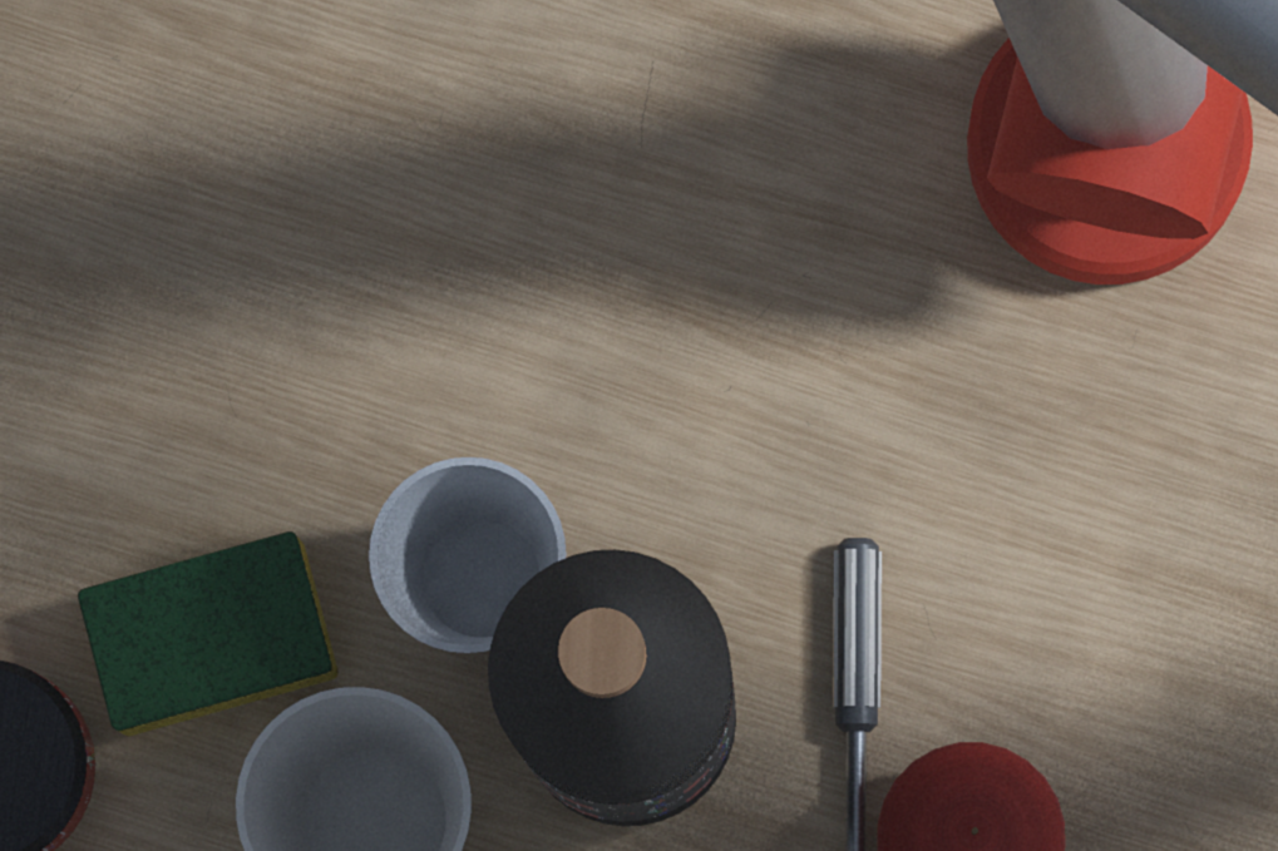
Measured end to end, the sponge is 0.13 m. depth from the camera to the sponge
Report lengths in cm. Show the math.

True span = 13.0 cm (given)
Opposite edges: (95, 665), (319, 603)
Span in the image = sqrt((319 - 95)^2 + (665 - 603)^2) = 232 px
Focal length ≈ 5070 px
Depth = focal length * true span / span in the image = 5070 * 13.0 / 232 = 284.1 cm
